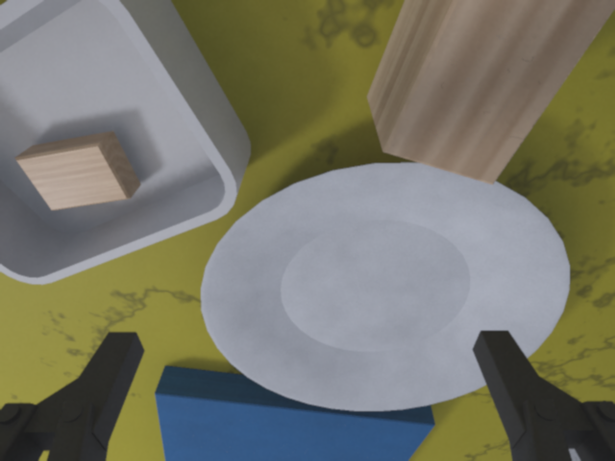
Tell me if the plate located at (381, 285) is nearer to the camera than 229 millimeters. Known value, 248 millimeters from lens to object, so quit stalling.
Nope
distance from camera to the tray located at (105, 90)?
178 millimeters
